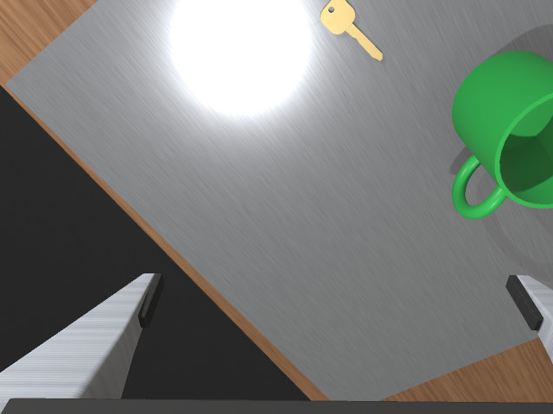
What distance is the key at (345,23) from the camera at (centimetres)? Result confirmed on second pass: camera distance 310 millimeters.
That's given as 31 cm.

